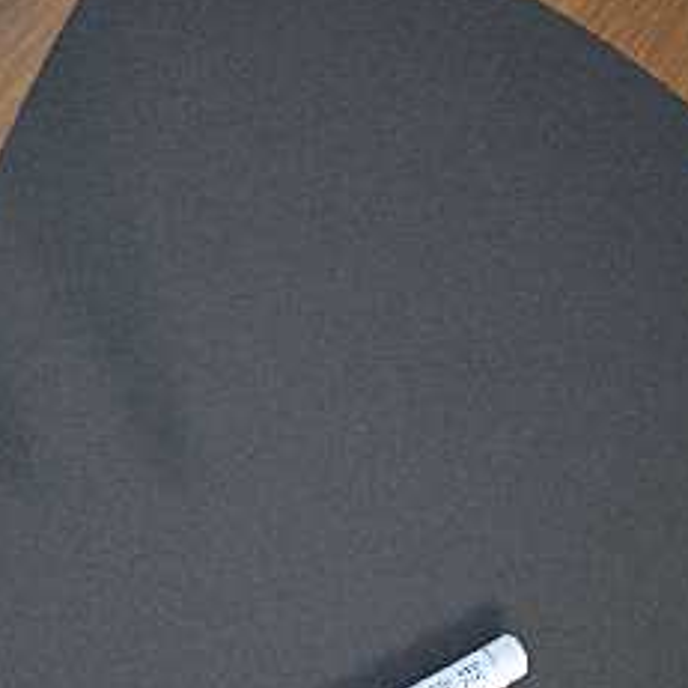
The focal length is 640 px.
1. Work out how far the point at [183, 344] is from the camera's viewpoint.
Close to 14.8 centimetres.
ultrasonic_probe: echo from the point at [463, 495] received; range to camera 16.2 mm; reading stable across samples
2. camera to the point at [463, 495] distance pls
I think there's been a mix-up: it looks like 16.2 centimetres, not 16.2 mm.
